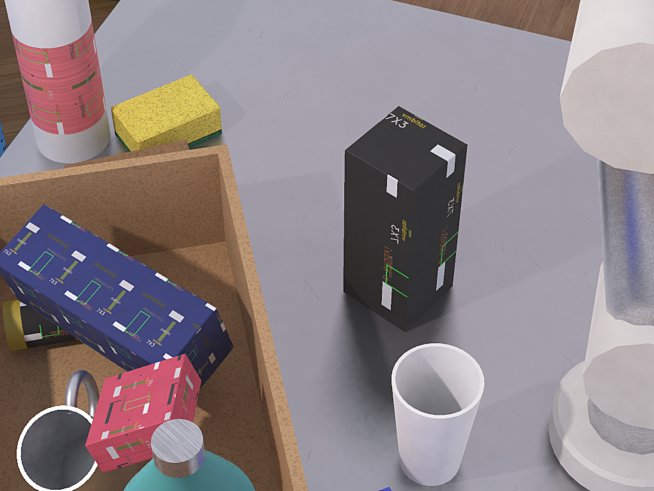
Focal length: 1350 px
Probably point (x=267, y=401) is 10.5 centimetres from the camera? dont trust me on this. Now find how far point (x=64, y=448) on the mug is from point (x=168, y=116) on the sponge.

About 39.3 centimetres.

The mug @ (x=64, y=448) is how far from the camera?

About 110.7 centimetres.

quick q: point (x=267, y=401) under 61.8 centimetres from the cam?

No.

